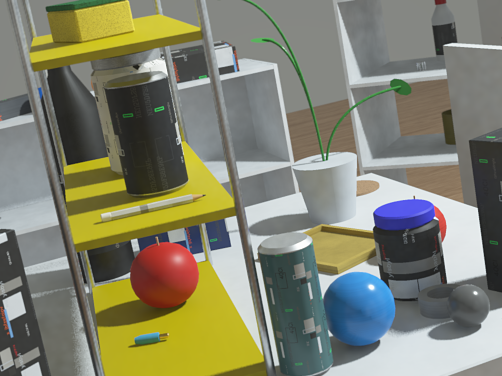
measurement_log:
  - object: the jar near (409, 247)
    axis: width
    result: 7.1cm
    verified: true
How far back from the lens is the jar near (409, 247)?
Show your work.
Physical size = 7.1 cm (your figure)
Opposite edges: (377, 255), (441, 245)
Size in the image = sqrt((441 - 377)^2 + (255 - 245)^2) = 65 px
Focal length: about 1000 px
Distance = focal length * physical size / size in the image = 1000 * 7.1 / 65 = 109.2 cm
